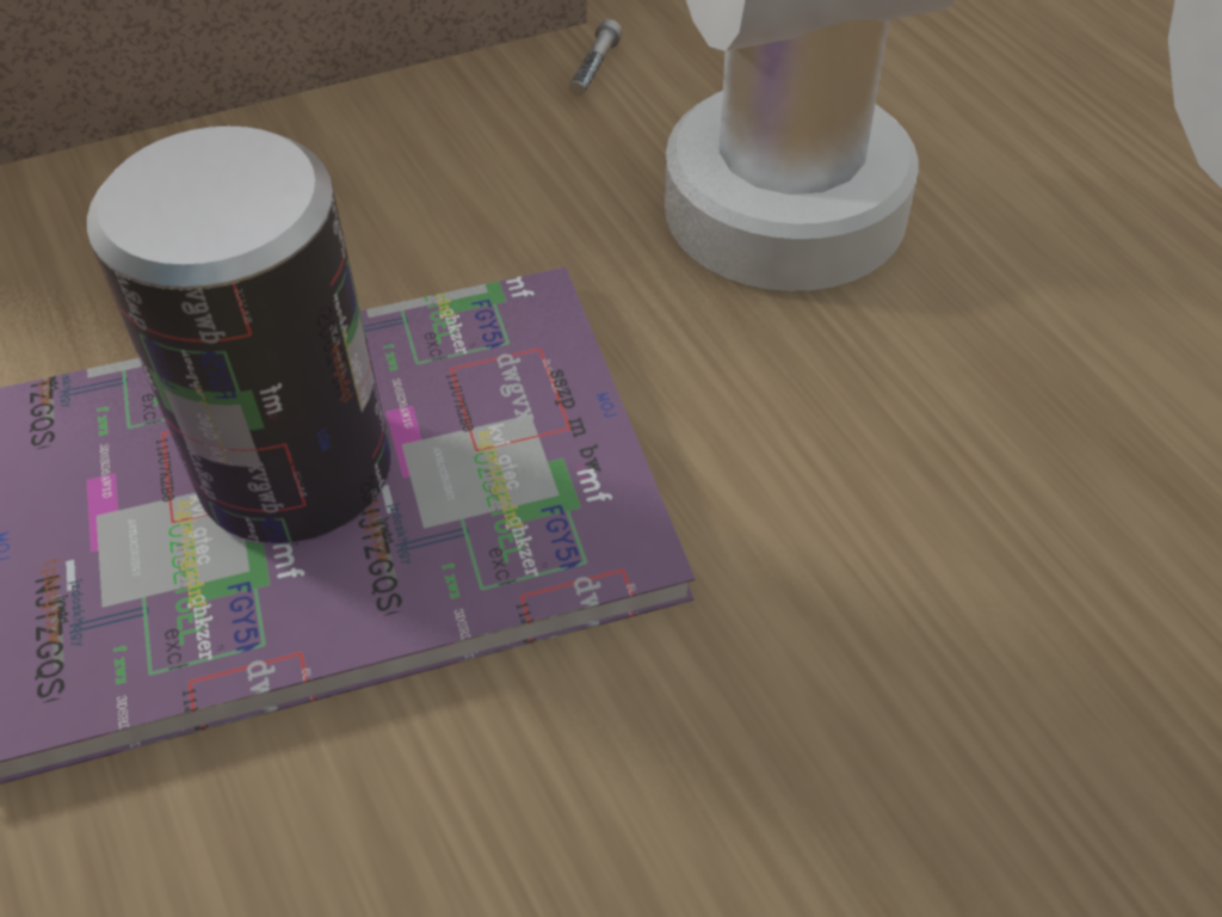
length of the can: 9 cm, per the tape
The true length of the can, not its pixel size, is 9 cm.
